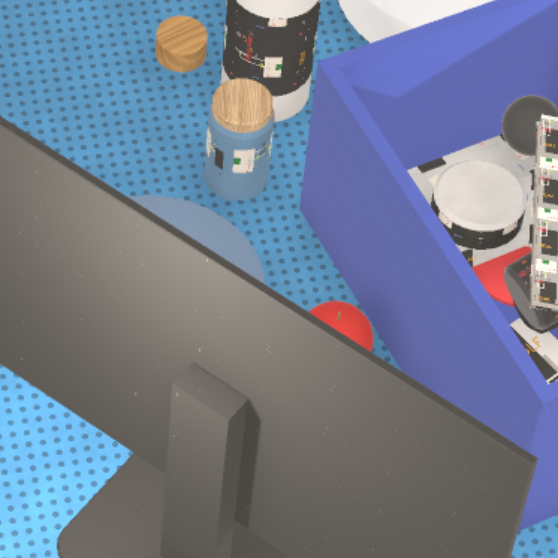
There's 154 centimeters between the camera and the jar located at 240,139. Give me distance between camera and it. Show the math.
Distance from the camera ≈ 154.0 cm, as given
There's nothing to calculate: the depth is 154.0 cm.
